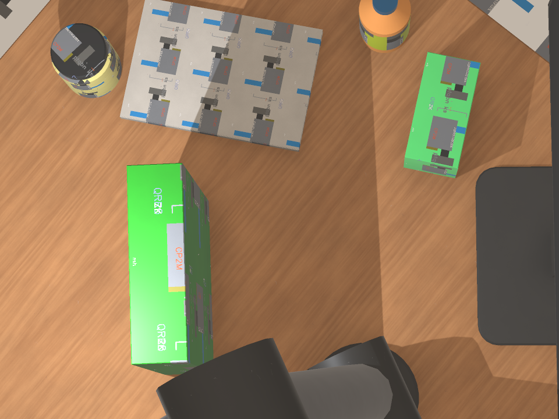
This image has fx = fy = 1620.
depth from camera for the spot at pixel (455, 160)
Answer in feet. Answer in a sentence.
The depth is 6.4 feet.
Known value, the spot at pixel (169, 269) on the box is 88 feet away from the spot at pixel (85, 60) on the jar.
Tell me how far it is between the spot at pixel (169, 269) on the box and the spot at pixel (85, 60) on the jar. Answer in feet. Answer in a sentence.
88 feet can't be right. It looks like about 1.1 feet.
